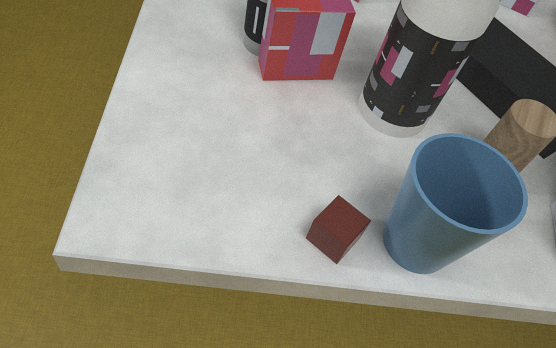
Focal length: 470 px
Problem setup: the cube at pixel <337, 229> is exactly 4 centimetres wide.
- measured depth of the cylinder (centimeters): 45
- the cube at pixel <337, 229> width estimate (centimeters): 4
